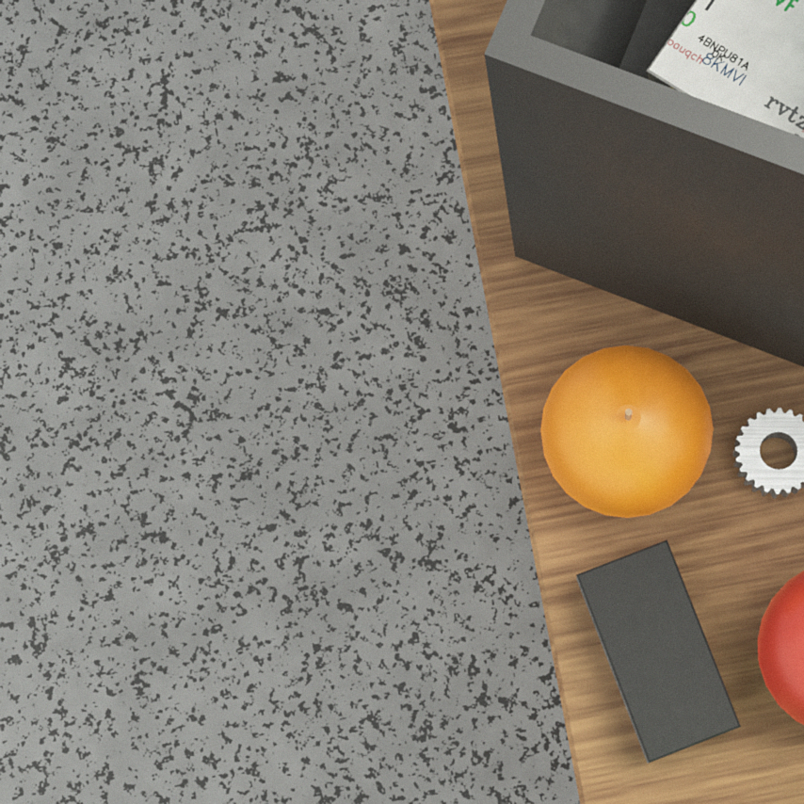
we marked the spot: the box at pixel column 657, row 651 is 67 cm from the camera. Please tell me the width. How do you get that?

Depth ≈ 67.0 cm (from the question)
Edge pixels: (611, 669), (703, 633)
Span in pixels = √((703 - 611)² + (669 - 633)²) = 99 px
Focal length ≈ 1920 px
True span = depth · span in pixels / focal length = 67.0 · 99 / 1920 = 3.5 cm
